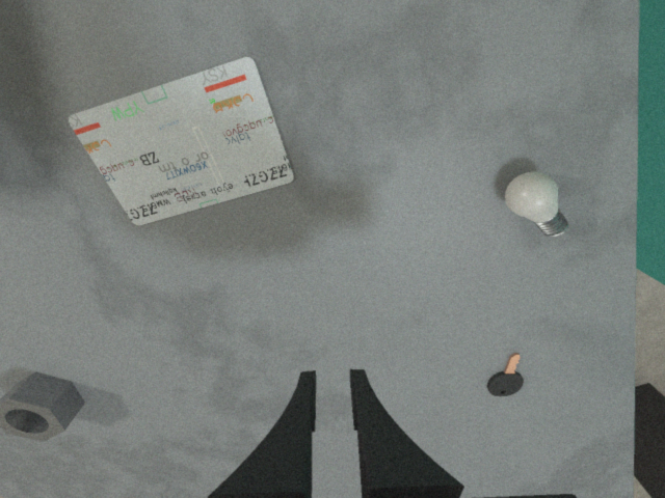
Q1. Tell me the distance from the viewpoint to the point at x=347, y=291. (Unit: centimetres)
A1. around 18.4 cm

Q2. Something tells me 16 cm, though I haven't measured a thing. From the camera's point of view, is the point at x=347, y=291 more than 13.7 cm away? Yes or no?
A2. yes

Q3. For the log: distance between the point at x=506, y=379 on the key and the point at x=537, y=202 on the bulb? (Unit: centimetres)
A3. around 14.3 cm

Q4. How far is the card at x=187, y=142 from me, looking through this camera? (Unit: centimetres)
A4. around 14.2 cm

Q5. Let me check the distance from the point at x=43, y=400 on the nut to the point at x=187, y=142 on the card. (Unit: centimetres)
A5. around 19.3 cm

